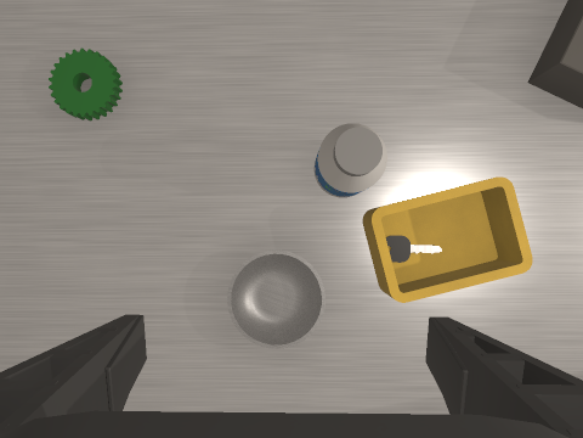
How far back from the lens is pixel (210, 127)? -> 416 mm
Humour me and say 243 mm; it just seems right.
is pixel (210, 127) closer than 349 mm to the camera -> no
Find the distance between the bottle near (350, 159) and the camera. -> 317 mm
